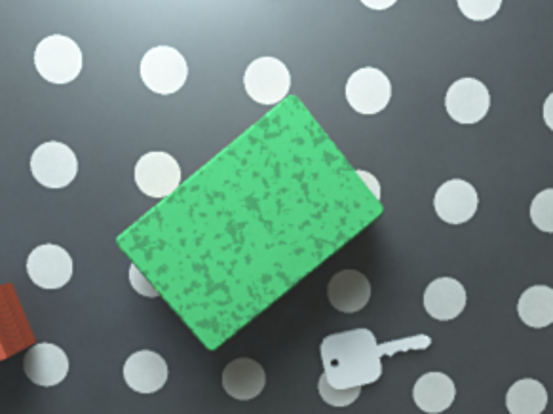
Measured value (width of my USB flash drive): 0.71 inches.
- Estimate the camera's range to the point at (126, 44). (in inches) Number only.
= 10.3
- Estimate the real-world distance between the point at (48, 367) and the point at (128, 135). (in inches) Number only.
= 4.3
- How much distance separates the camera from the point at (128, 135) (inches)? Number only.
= 10.3
